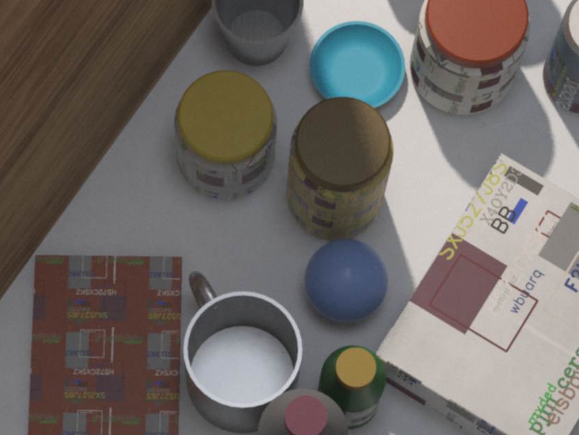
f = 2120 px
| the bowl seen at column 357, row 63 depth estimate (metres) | 1.78 |
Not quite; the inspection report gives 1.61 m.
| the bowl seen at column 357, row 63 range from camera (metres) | 1.61 |
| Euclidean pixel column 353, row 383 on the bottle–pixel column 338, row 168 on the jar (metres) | 0.15 |
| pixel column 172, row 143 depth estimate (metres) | 1.59 |
